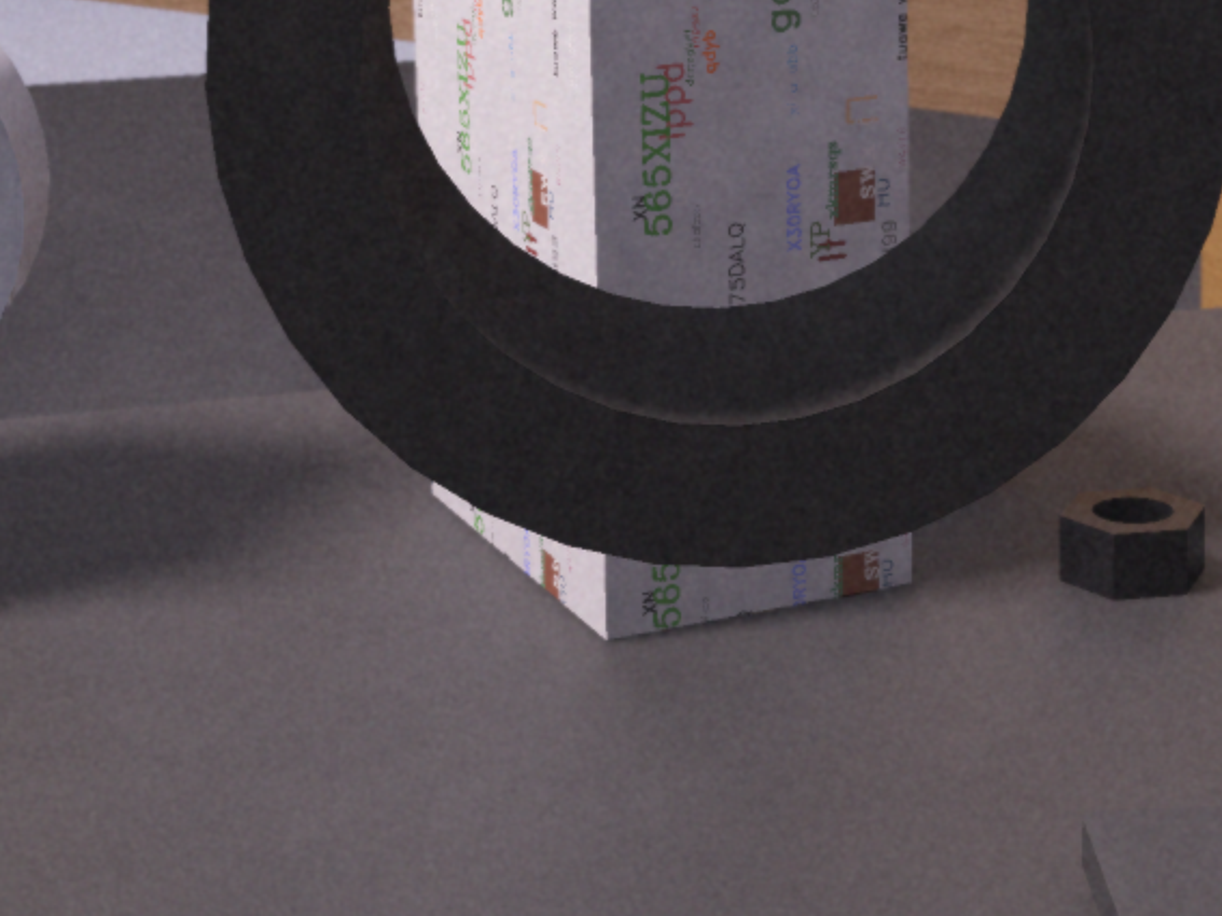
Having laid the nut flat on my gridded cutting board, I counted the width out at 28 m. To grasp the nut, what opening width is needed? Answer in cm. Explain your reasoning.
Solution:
28 m can't be right, so I'll go by the picture.
Distance from the camera ≈ 59.9 cm
Endpoints: (1061, 544), (1203, 544)
Size in the image = 1203 - 1061 = 142 px
Focal length ≈ 3060 px
Physical size = distance from the camera · size in the image / focal length = 59.9 · 142 / 3060 = 2.8 cm
